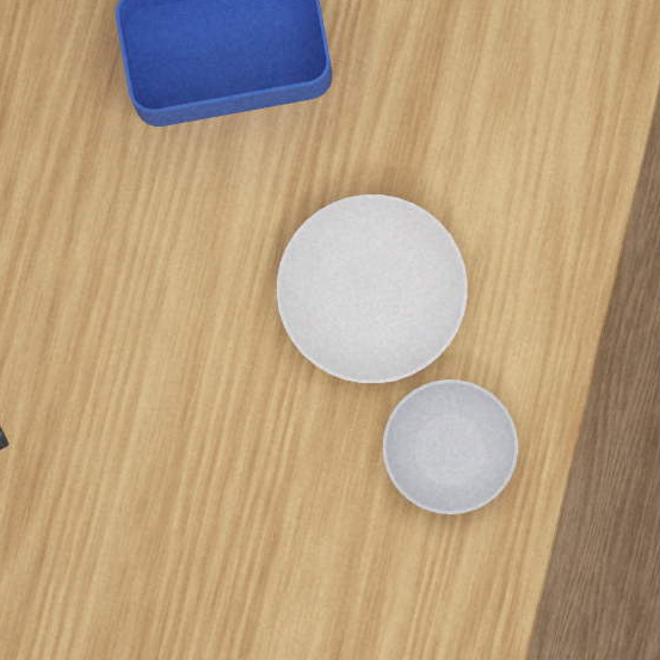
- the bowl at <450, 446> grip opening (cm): 12
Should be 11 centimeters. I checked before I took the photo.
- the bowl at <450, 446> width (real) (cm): 11
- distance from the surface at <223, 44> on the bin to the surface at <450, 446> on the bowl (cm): 39
